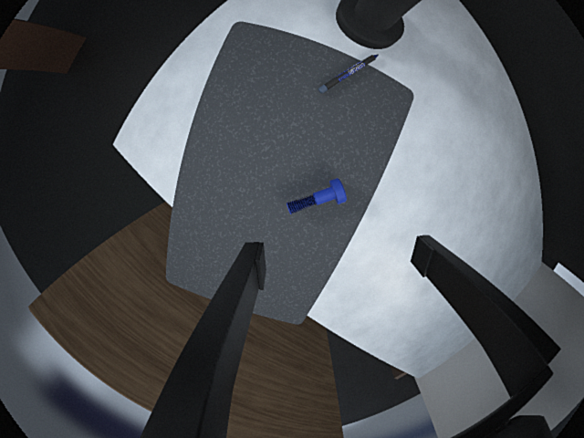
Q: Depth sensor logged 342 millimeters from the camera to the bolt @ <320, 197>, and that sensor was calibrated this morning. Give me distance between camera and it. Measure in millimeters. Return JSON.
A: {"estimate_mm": 342}
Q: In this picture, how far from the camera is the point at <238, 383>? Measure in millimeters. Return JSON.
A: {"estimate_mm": 654}
